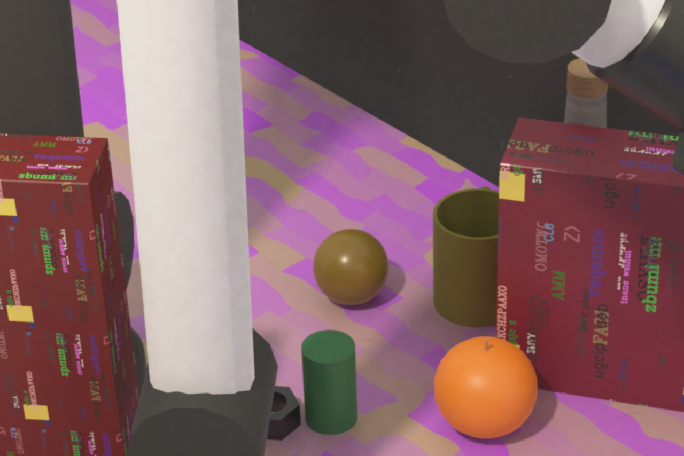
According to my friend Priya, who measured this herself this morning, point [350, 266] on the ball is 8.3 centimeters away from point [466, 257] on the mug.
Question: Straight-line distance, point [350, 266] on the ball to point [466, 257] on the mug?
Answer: 8.3 centimeters

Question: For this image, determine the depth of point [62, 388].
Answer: 109.7 centimeters

